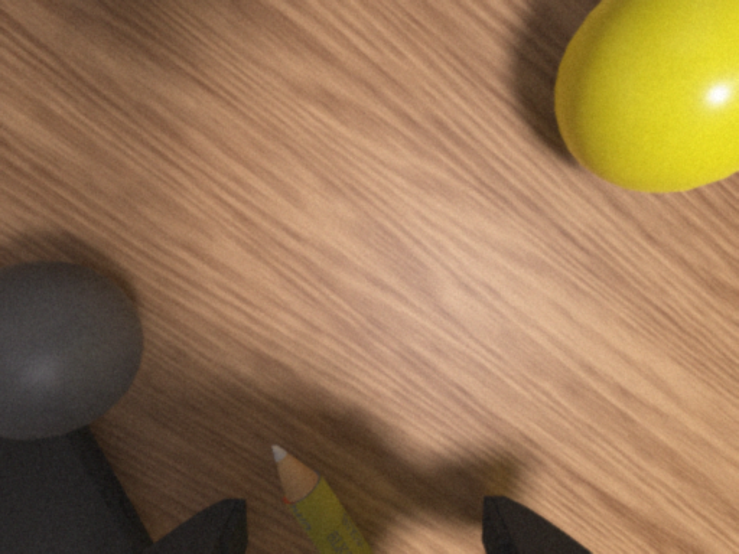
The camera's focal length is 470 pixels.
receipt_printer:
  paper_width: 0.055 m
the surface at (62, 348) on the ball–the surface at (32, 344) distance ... 0.005 m
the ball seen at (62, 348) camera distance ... 0.099 m
